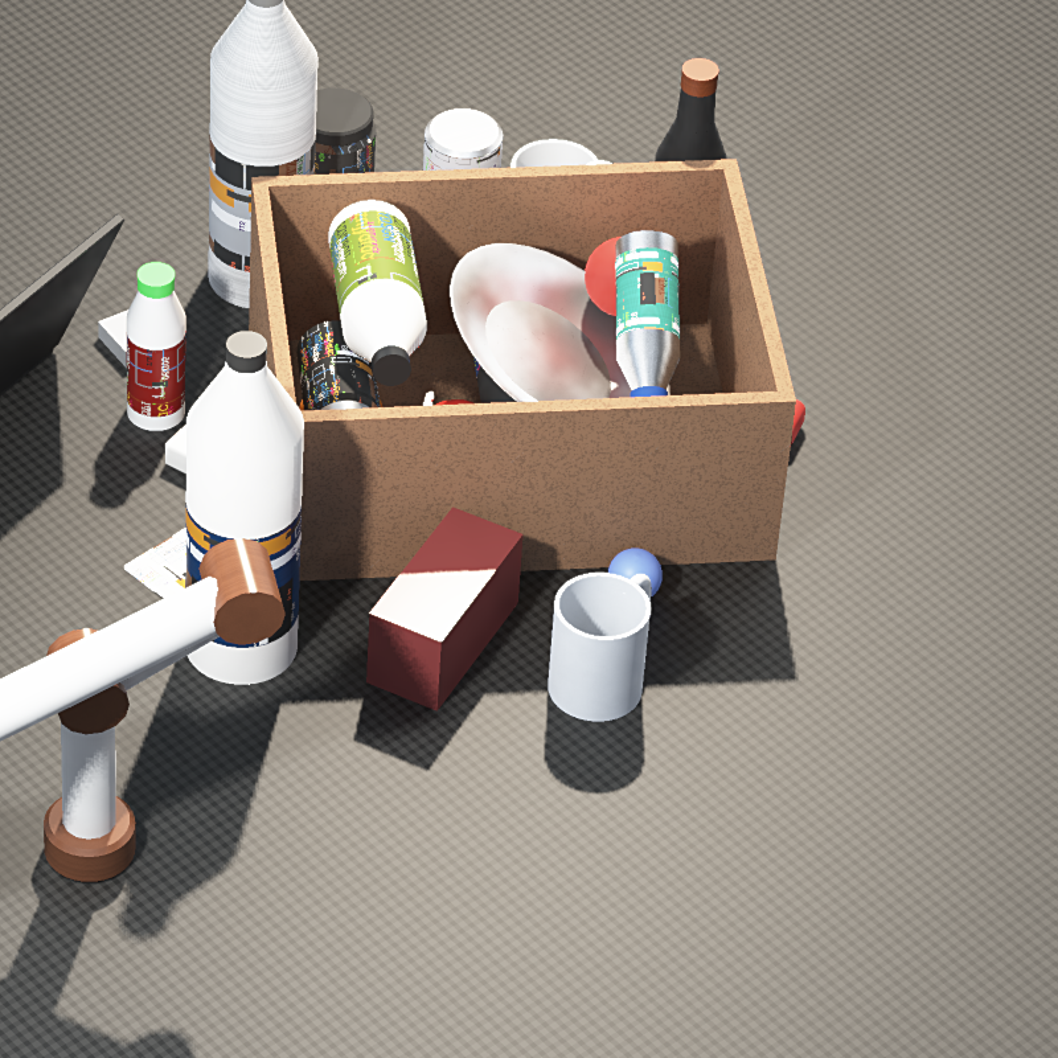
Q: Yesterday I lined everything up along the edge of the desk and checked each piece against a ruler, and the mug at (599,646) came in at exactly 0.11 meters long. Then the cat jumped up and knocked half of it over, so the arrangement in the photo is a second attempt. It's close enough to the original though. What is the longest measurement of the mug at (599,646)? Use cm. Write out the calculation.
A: Actual span ≈ 11.0 cm (your figure)
There's nothing to calculate: the length is 11.0 cm.
